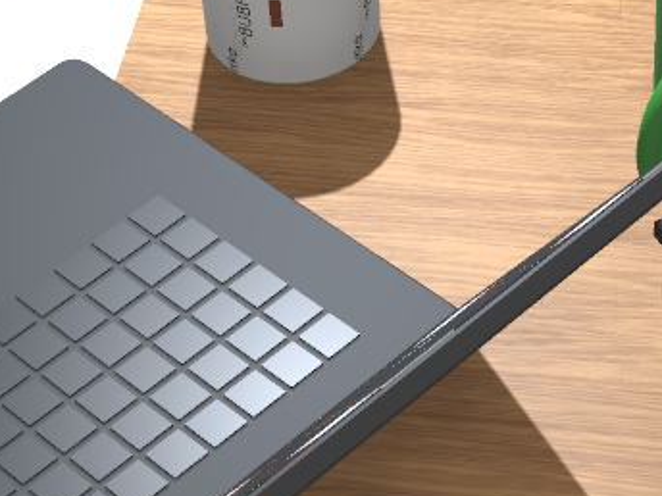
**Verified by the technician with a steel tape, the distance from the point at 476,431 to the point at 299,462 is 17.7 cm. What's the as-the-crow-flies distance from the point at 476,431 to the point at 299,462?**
It comes to 17.7 cm.

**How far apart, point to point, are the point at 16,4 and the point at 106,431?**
I get 19 cm.

